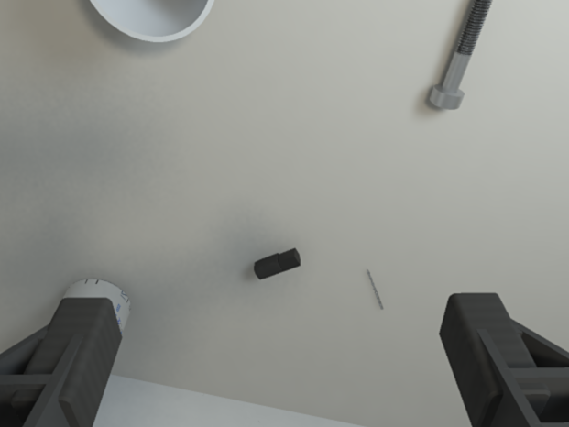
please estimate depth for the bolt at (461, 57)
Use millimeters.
337
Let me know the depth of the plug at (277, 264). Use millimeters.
451
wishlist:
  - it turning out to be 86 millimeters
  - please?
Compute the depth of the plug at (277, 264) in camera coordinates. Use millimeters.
451
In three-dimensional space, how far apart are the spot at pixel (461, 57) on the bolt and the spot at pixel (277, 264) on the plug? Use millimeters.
233
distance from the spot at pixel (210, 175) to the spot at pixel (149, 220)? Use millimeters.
77
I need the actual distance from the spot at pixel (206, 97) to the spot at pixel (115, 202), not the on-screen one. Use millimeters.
134
